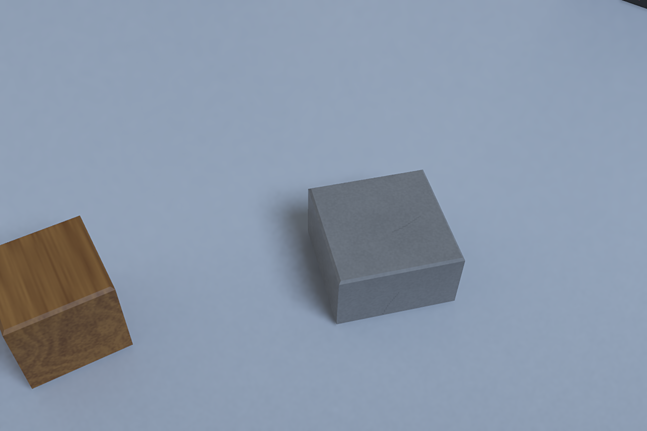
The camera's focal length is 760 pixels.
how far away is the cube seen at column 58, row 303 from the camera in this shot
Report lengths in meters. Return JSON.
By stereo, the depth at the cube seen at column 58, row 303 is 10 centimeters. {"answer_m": 0.1}
